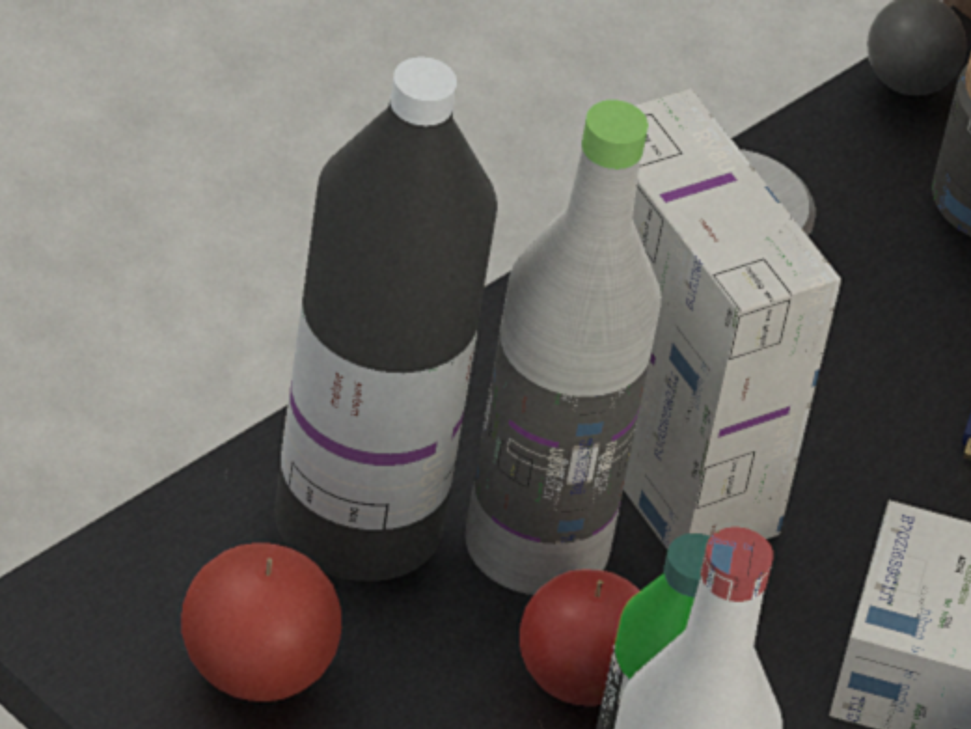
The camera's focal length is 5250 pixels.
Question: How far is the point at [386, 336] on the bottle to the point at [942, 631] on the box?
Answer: Roughly 0.32 m

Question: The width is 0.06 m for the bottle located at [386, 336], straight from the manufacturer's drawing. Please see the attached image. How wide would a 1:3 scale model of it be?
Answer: 0.02 m

